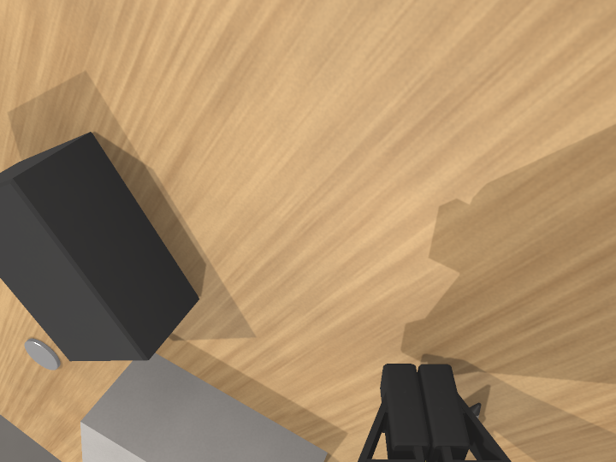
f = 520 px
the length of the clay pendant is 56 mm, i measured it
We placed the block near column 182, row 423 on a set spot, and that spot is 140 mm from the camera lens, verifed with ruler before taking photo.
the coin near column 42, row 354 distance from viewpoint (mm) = 182
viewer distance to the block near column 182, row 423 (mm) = 140
